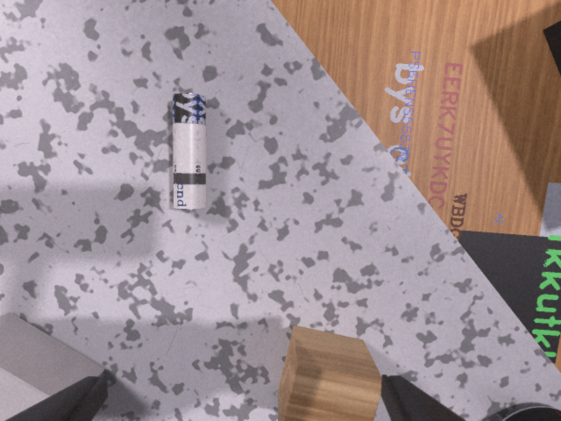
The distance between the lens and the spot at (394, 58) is 0.16 m.
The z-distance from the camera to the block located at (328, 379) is 0.137 m.
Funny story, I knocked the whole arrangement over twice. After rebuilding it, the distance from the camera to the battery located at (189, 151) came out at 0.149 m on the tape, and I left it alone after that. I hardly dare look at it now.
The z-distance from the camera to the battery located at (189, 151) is 0.149 m.
